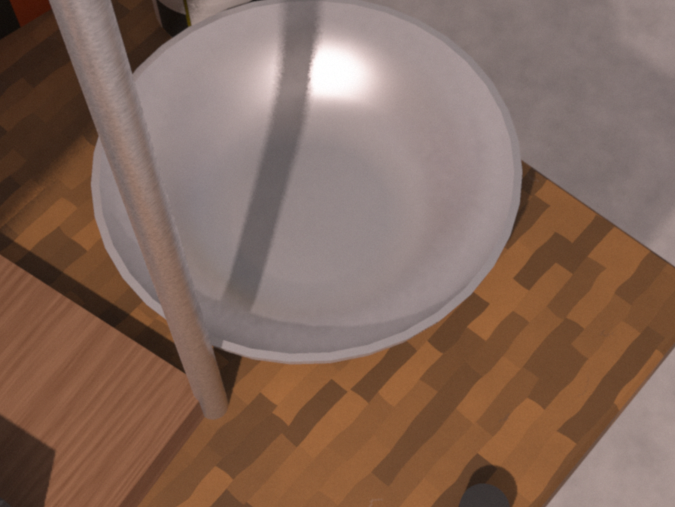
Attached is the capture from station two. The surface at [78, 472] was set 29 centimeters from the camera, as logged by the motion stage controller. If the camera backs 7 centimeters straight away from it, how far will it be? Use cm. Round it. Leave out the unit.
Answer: 36
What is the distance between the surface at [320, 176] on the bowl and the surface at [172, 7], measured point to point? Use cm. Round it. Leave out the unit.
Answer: 7
